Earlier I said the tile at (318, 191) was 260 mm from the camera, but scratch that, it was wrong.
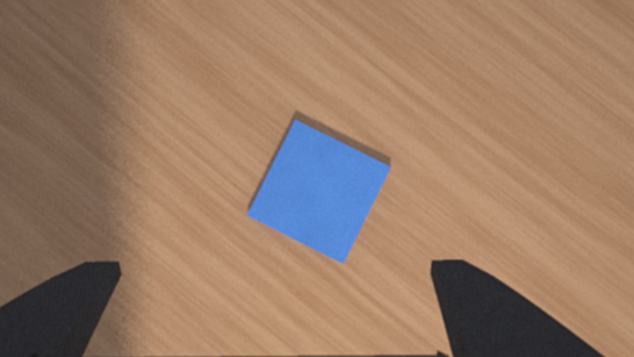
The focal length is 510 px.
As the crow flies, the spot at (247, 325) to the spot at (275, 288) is 27 mm.
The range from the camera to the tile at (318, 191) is 308 mm.
